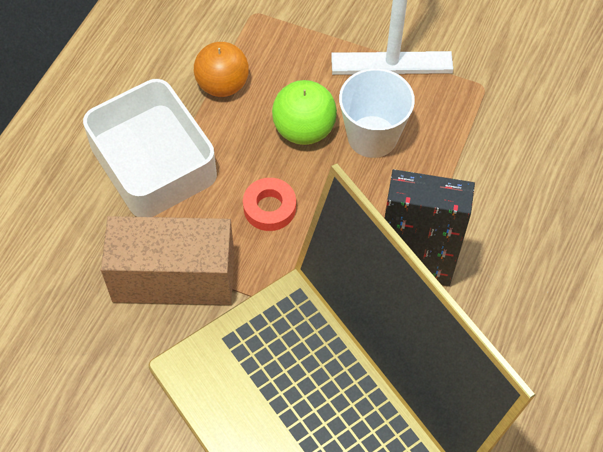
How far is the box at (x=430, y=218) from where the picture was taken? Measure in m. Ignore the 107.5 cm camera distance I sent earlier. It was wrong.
1.153m.
